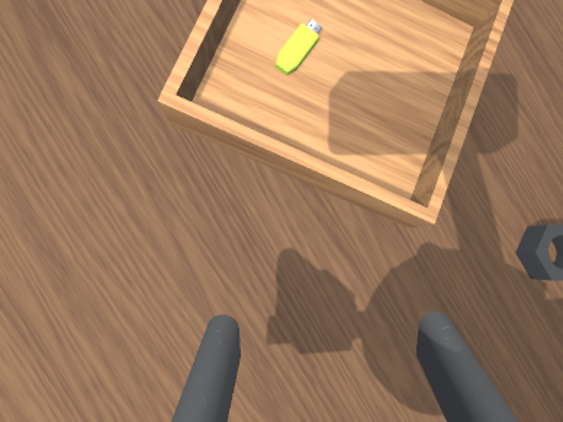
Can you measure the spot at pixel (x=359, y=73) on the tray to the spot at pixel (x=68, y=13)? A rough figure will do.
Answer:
16 cm
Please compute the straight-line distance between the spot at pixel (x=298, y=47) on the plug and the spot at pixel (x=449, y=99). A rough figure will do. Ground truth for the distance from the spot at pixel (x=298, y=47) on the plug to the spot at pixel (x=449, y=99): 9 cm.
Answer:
9 cm
